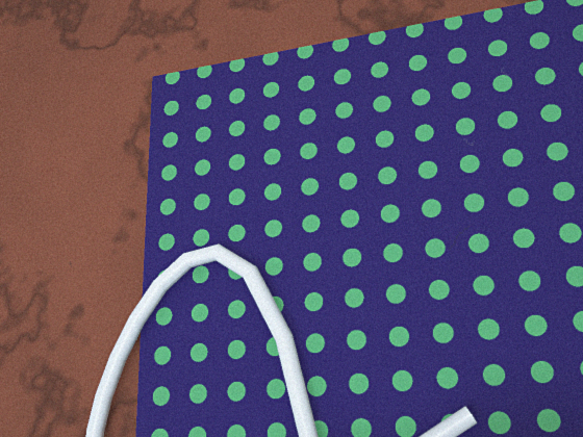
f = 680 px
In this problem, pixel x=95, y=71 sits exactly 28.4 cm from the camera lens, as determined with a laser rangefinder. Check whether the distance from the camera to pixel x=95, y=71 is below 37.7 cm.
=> Yes
